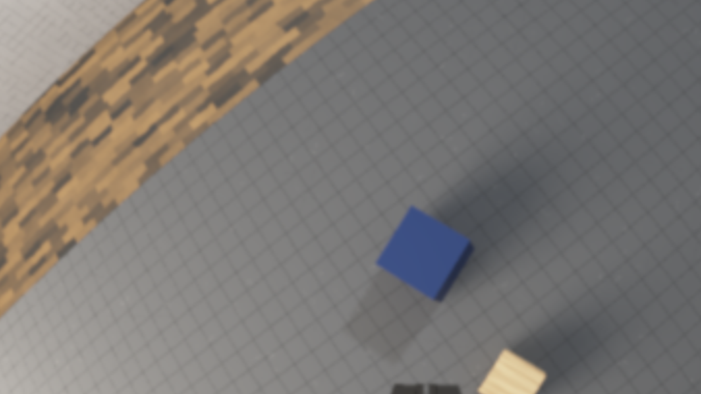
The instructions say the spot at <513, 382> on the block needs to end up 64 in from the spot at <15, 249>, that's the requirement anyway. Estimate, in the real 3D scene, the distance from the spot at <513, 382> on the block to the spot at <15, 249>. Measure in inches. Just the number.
51.6
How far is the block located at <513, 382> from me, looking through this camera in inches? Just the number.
15
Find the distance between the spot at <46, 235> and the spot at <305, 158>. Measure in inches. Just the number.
41.5
